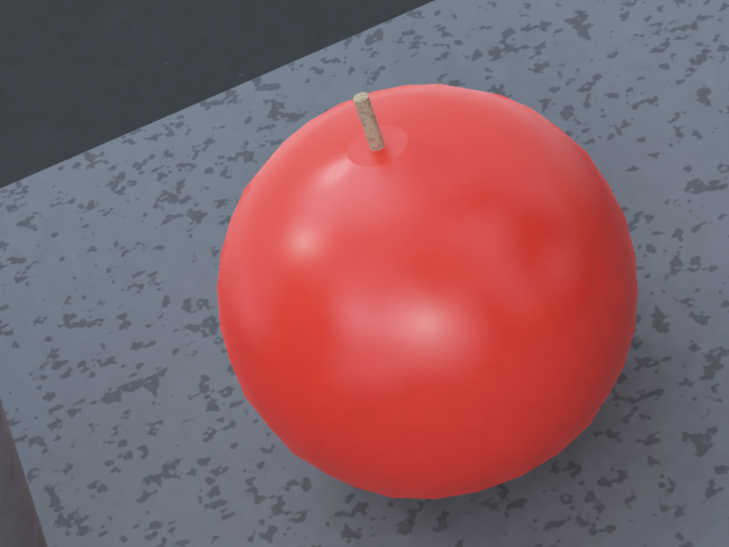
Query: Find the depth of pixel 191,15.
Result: 226.4 cm
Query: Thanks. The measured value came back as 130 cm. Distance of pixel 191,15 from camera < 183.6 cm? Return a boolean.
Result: true
